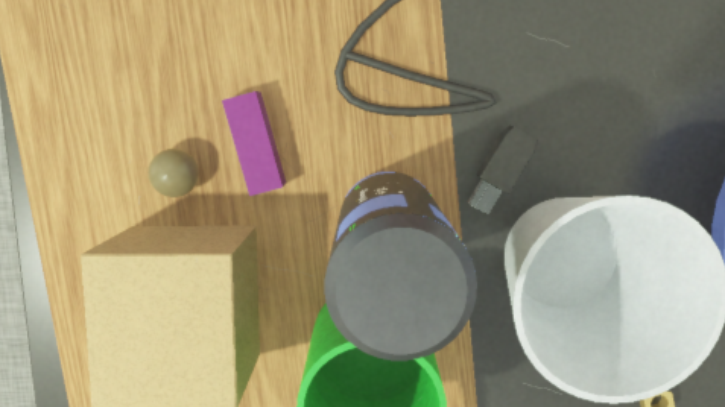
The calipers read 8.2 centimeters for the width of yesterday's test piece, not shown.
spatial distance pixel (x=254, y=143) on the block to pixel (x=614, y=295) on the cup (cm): 20.8
